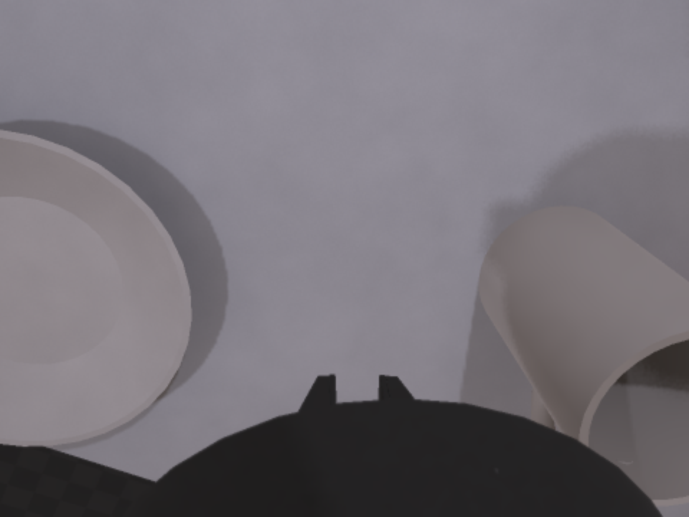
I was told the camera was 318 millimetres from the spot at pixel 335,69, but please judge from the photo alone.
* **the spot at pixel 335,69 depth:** 251 millimetres
